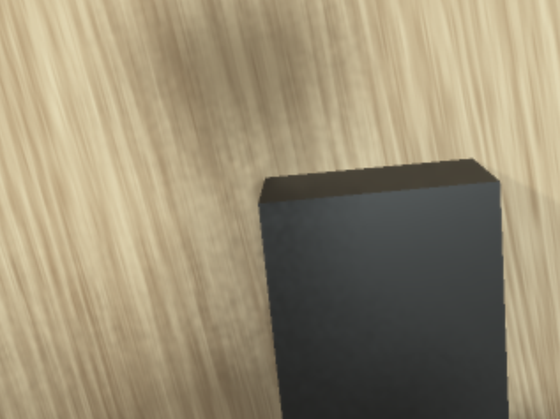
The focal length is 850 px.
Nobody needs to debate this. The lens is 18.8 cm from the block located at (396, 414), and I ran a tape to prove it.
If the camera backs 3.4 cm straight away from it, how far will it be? It works out to 22.2 cm.
